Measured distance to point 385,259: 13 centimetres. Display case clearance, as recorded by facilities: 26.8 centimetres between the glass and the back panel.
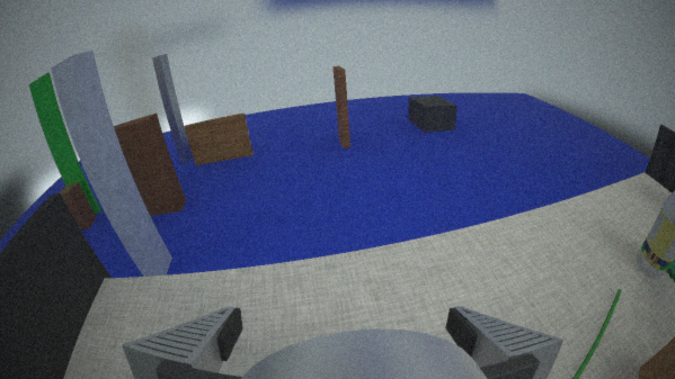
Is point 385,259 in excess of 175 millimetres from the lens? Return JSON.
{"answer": false}
